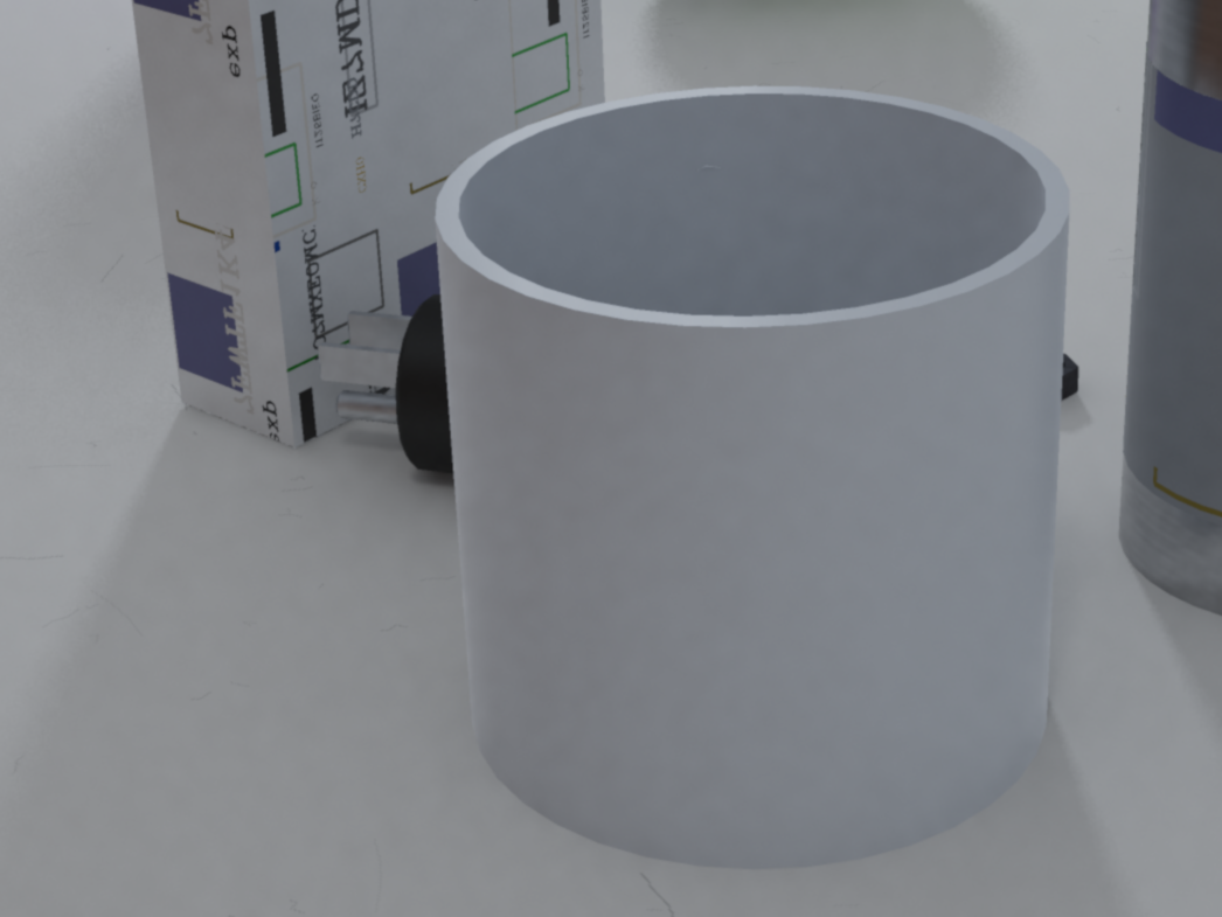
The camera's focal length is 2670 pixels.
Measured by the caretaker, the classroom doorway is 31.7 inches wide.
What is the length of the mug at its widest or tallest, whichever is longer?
4.4 inches

